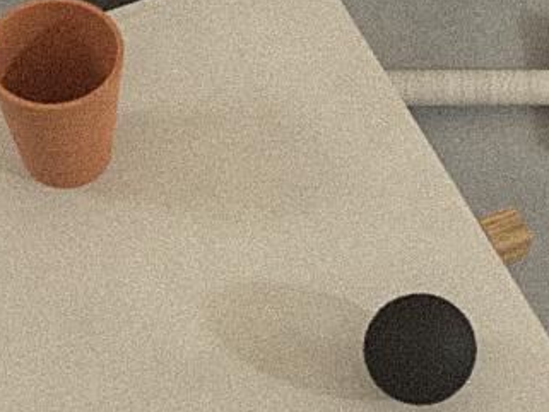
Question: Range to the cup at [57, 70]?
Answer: 31.4 inches.

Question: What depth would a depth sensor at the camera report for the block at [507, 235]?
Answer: 40.5 inches.

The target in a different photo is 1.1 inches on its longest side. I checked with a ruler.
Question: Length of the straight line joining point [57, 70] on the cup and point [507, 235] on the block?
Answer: 14.1 inches.

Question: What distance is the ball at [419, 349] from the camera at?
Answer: 27.7 inches.

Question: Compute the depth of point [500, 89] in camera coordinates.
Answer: 43.2 inches.

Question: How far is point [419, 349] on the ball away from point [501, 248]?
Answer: 13.1 inches.

